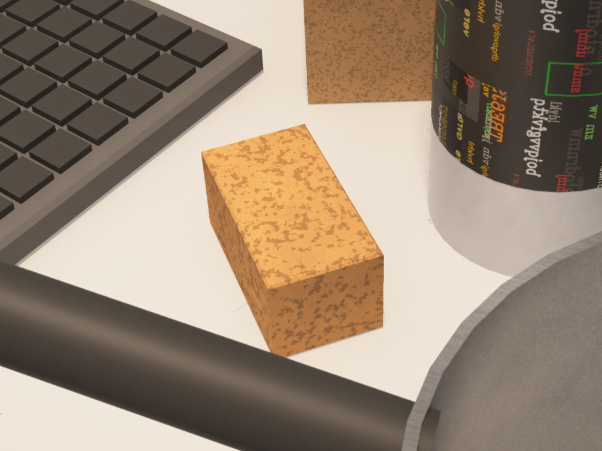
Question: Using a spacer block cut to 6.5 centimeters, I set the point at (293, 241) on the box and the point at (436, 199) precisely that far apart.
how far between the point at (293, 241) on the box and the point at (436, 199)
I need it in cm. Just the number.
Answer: 6.5

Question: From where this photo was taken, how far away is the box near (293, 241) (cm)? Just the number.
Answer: 37.2

